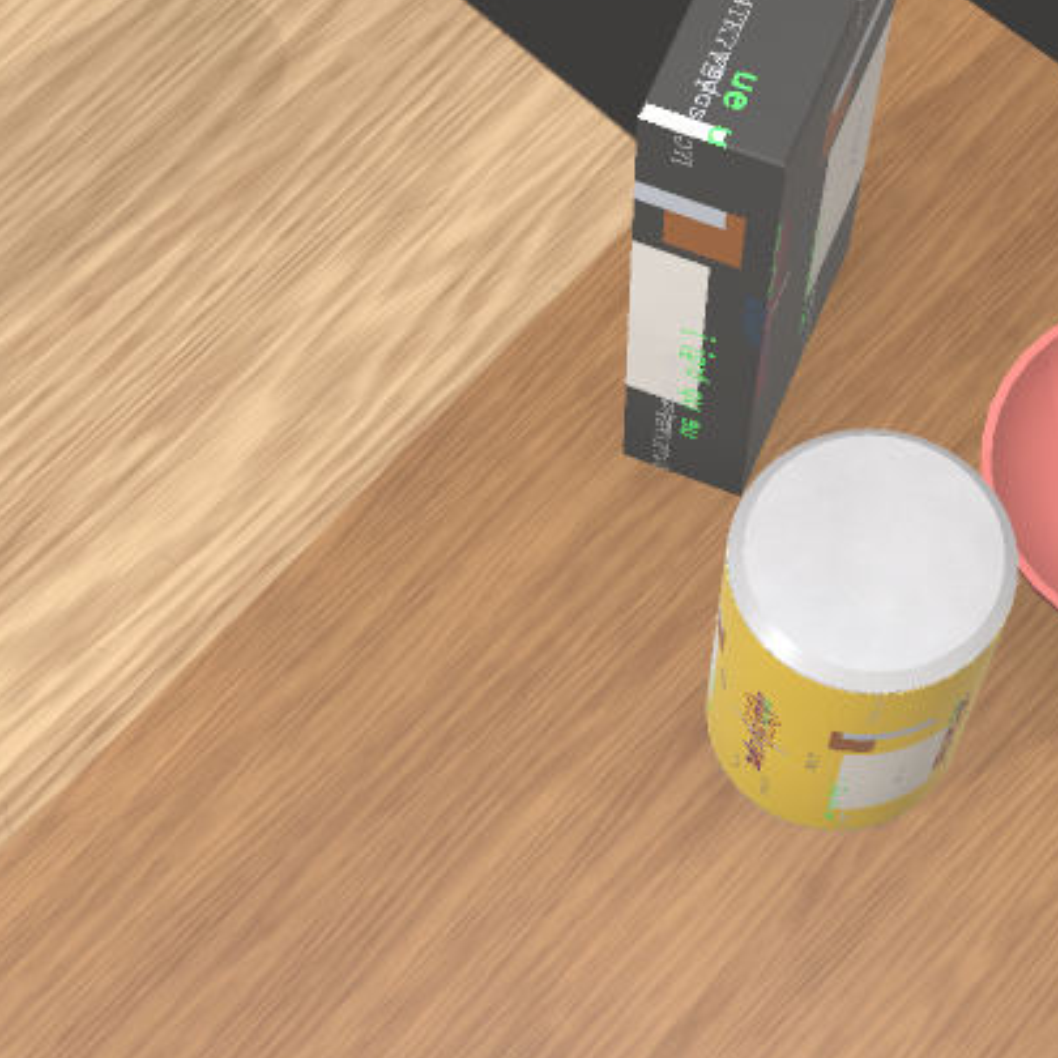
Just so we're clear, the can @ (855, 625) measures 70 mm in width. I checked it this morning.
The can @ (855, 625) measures 70 mm across.
